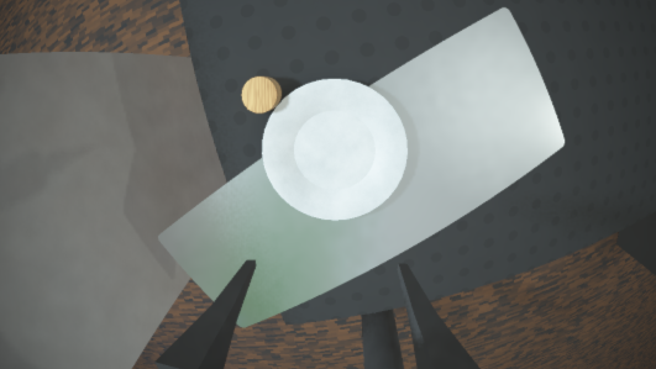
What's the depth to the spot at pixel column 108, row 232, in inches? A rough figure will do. approximately 21 in
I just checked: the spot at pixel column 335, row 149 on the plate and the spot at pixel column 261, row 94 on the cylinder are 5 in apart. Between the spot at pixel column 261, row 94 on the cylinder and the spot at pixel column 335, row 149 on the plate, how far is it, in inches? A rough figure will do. 5 in
